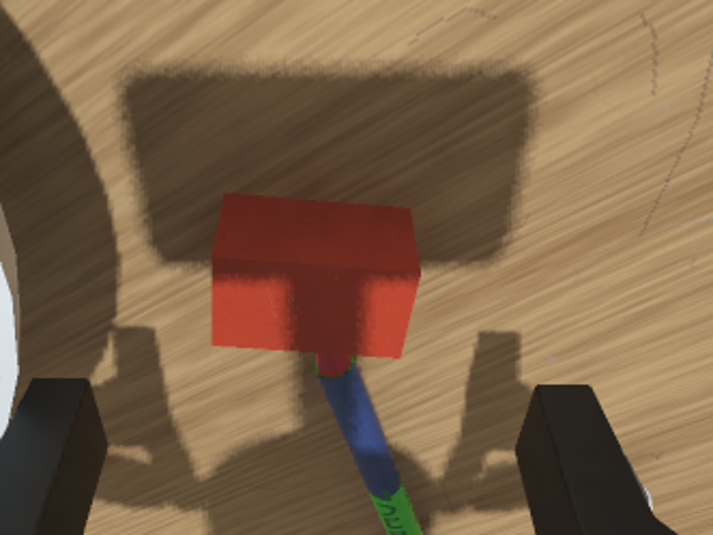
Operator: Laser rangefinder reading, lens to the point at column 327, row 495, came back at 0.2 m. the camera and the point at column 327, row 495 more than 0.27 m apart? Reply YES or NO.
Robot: NO
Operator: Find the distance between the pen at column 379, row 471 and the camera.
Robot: That's 0.177 m.
